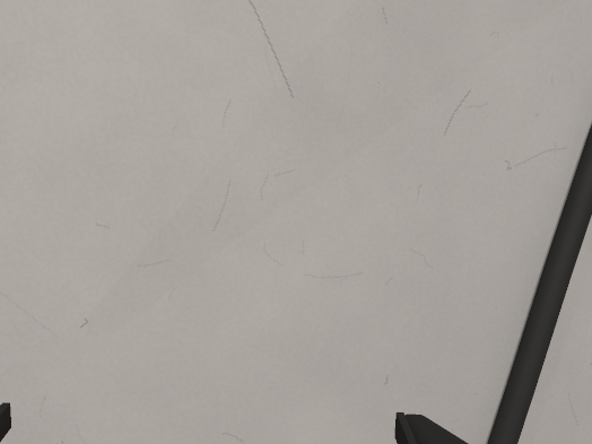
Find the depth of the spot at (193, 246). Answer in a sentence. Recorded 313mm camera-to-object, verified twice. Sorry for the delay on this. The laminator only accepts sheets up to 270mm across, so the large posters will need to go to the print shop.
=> The camera is separated from the spot at (193, 246) by 313mm.
